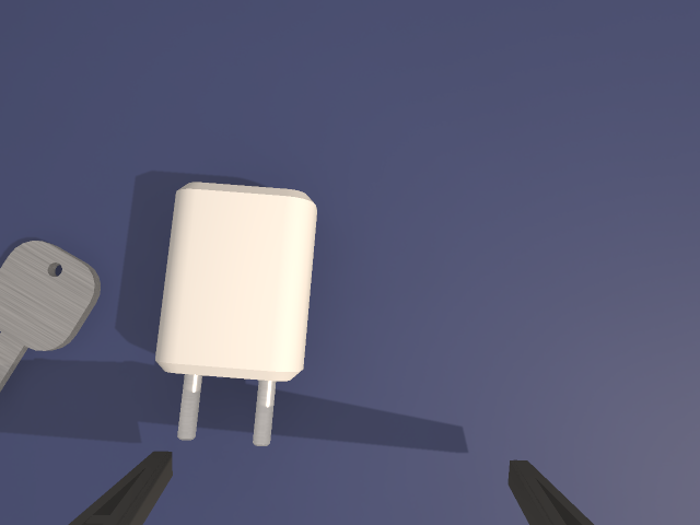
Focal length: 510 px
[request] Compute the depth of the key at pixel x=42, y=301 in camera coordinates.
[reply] 0.14m.
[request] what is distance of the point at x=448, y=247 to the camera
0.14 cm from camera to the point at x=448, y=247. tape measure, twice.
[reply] 0.14 cm can't be right. It looks like about 0.145m.
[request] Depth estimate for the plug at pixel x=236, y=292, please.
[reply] 0.123m.
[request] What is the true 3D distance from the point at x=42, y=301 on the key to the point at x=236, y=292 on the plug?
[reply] 0.06m.
